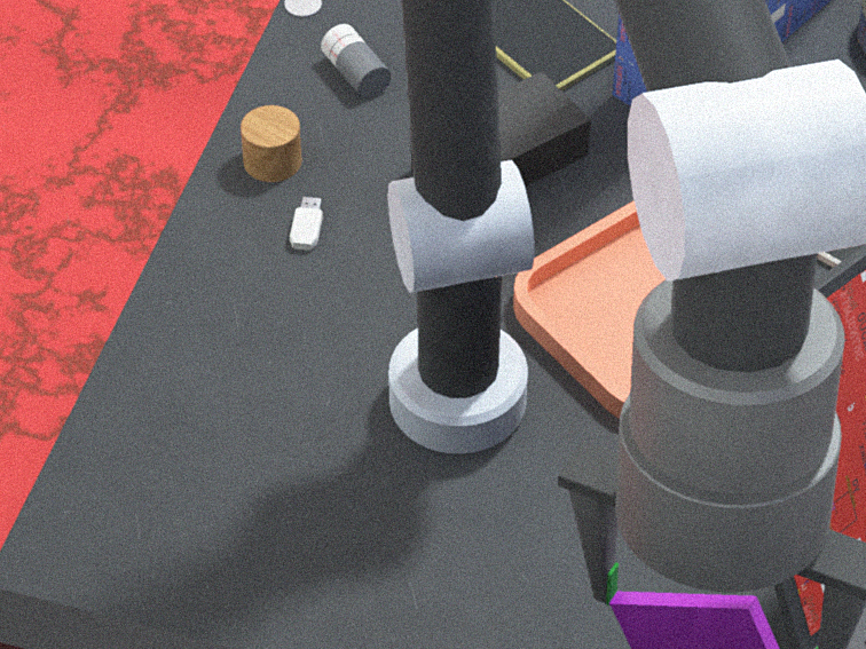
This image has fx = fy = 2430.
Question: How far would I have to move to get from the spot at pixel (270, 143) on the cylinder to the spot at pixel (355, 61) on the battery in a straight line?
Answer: 0.1 meters

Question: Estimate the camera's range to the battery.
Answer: 1.64 meters

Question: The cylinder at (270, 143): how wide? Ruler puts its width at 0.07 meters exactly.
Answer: 0.07 meters

